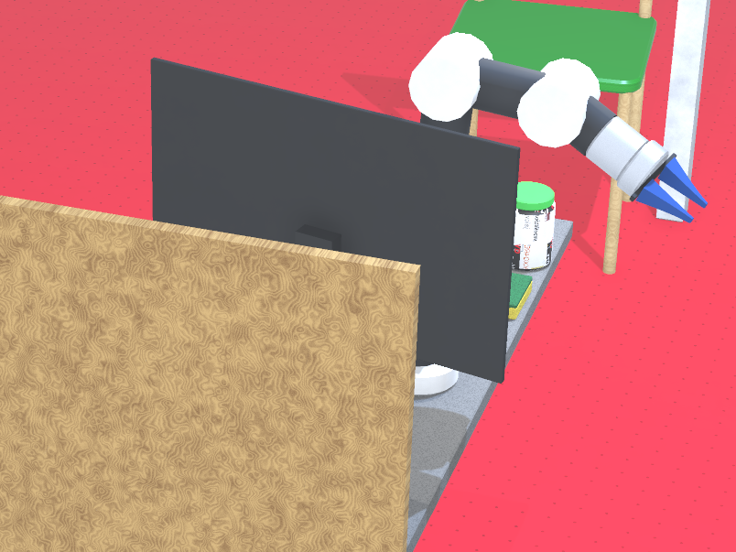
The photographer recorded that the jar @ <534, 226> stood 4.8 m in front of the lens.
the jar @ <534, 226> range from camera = 4.8 m
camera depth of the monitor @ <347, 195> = 4.07 m
